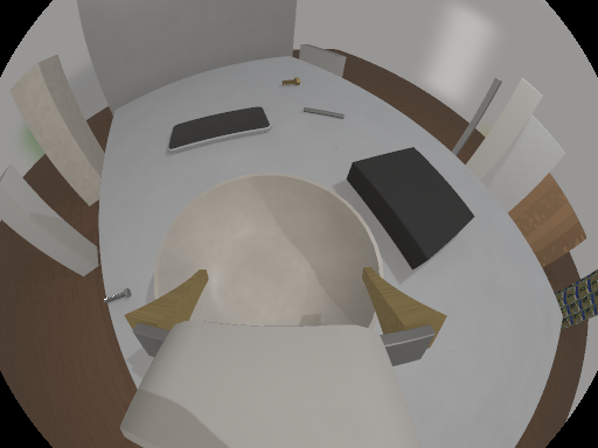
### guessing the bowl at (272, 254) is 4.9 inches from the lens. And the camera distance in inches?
6.7

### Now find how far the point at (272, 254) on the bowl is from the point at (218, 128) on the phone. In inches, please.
7.8

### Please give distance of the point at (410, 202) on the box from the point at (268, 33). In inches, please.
23.9

